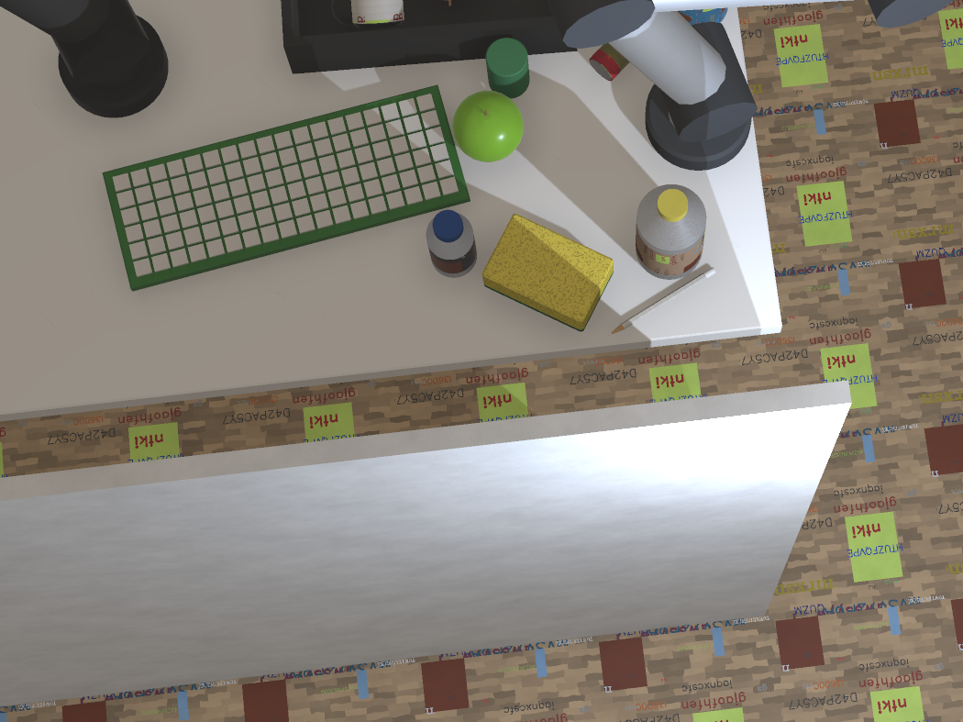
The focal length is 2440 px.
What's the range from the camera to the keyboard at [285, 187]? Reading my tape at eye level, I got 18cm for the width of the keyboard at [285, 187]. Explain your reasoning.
True span ≈ 18.0 cm (as stated)
Opposite edges: (269, 128), (300, 245)
Apparent span = √((300 - 269)² + (245 - 128)²) = 121 px
Distance = focal length · true span / apparent span = 2440 · 18.0 / 121 = 363.0 cm
